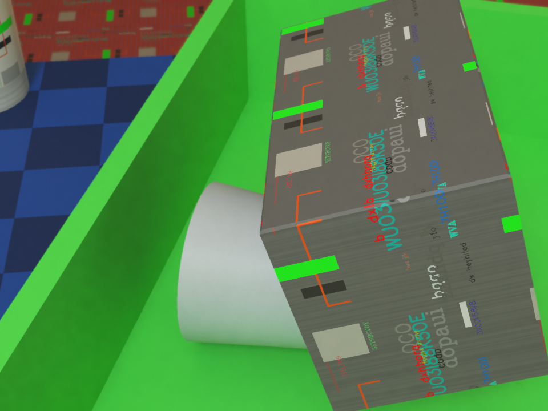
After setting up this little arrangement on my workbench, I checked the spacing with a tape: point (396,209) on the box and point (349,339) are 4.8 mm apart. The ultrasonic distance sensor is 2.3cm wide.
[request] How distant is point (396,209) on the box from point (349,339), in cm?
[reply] 4.8 mm can't be right. It looks like about 4.8cm.
